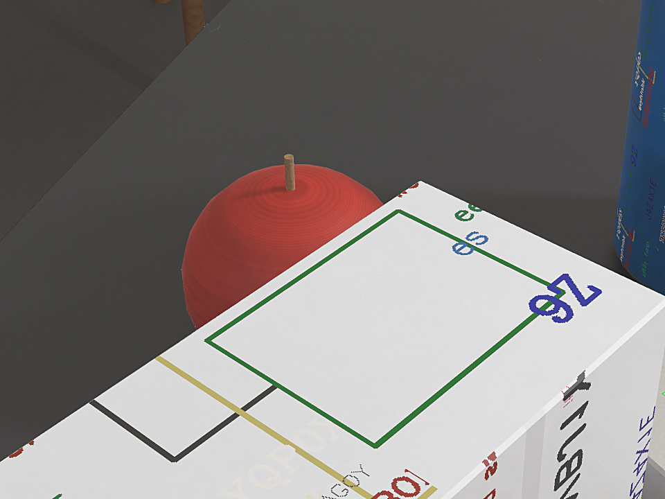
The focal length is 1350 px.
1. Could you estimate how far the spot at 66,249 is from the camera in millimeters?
Roughly 440 millimetres
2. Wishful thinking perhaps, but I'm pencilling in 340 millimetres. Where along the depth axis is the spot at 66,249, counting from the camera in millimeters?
Roughly 440 millimetres
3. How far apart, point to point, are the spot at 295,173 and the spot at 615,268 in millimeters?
Roughly 116 millimetres
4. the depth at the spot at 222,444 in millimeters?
Roughly 230 millimetres
